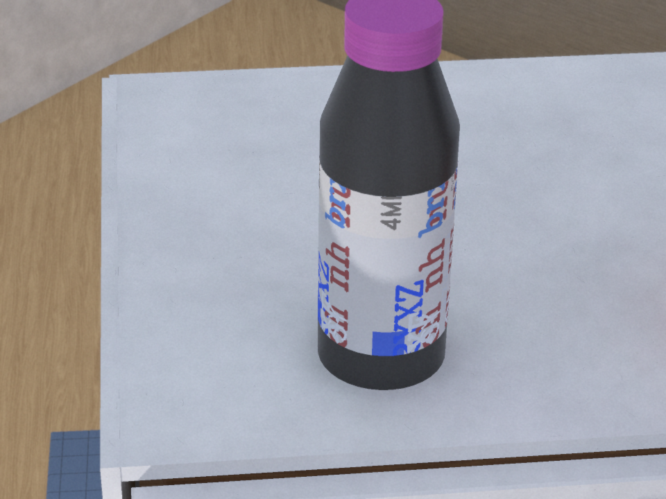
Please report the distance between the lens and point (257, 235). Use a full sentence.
The range from the camera to point (257, 235) is 66.2 cm.
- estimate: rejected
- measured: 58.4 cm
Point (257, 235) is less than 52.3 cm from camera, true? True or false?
False
